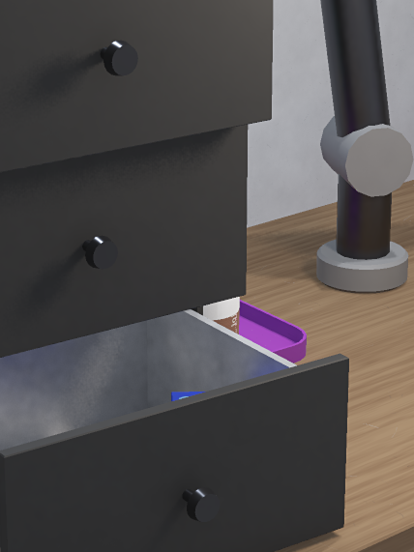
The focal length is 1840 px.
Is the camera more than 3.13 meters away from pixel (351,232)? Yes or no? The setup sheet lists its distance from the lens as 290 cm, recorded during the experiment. no
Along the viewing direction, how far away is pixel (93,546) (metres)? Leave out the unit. 1.94
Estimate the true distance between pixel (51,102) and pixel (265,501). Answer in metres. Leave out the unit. 0.51
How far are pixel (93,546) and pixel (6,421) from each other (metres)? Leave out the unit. 0.41
